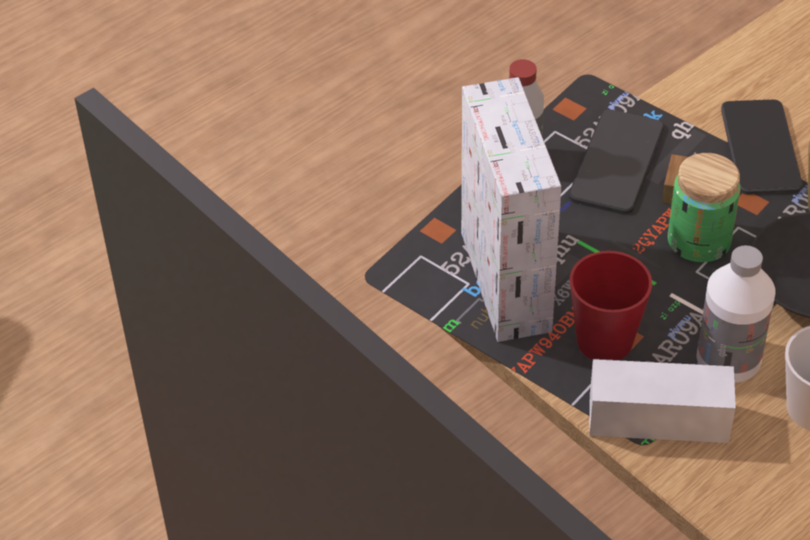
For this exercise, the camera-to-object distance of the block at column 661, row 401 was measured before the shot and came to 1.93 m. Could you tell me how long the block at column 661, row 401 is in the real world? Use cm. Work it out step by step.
Distance = 193.0 cm (your figure)
Edges: (589, 397), (735, 405)
Size in the image = sqrt((735 - 589)^2 + (405 - 397)^2) = 146 px
Focal length ≈ 1810 px
Real size = distance * size in the image / focal length = 193.0 * 146 / 1810 = 15.6 cm
